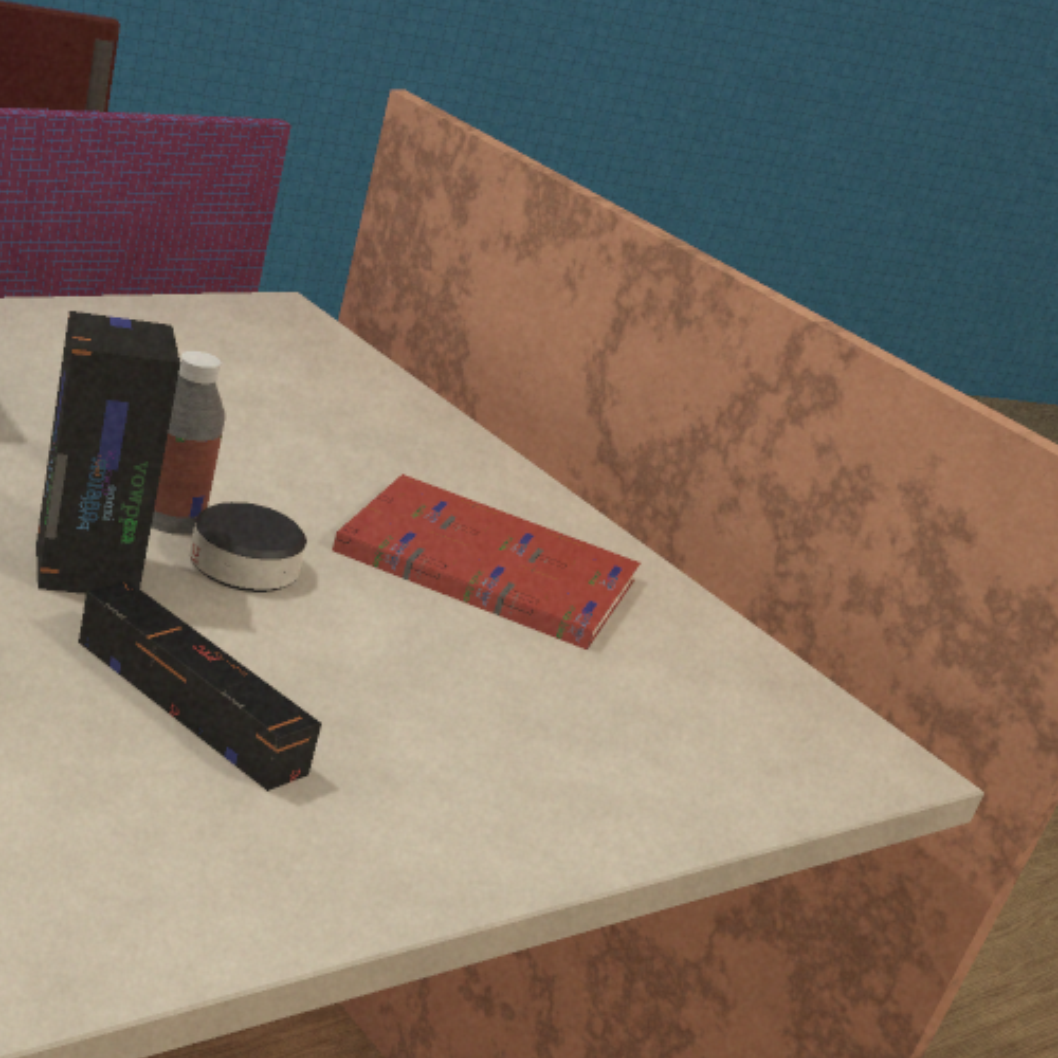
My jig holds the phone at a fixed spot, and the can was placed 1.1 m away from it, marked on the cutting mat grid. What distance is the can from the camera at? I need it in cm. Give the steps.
Depth ≈ 110.0 cm (your figure)
No estimate is needed, so the answer is 110.0 cm.
